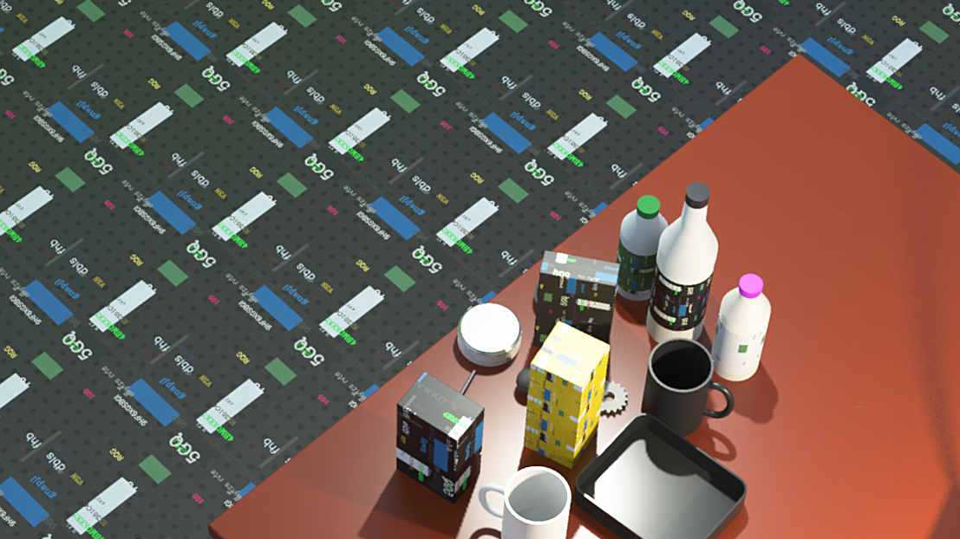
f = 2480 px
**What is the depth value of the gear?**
about 3.28 m

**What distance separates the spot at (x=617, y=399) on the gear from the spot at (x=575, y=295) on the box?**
about 0.16 m

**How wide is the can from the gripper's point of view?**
about 0.08 m

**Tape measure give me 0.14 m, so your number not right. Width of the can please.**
0.14 m

